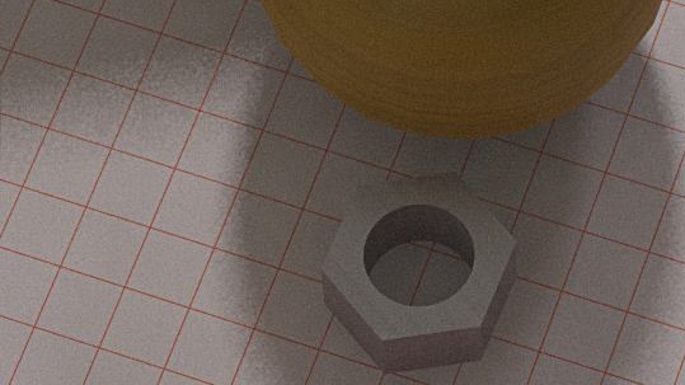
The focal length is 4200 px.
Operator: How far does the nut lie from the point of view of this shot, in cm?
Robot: 63.9 cm
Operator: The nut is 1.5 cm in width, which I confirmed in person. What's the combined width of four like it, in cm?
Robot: 6 cm
